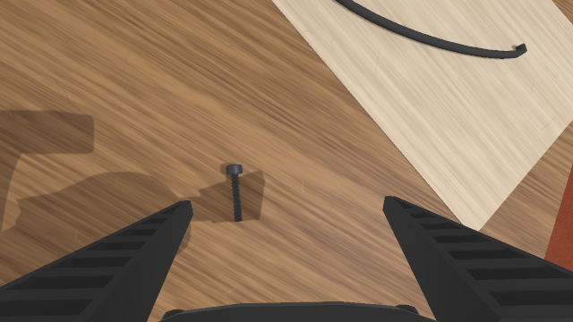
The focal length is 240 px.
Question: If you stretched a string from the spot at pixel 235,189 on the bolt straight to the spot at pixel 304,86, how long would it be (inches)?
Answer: It comes to 4 inches.

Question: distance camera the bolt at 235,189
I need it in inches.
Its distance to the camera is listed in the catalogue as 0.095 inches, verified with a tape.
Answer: 0.095 inches can't be right. It looks like about 6 inches.

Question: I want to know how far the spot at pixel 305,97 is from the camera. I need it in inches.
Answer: Roughly 7 inches from the viewpoint.

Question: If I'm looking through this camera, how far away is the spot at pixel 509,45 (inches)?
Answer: 9 inches, roughly.

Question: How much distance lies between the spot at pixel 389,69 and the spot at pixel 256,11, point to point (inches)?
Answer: Close to 5 inches.

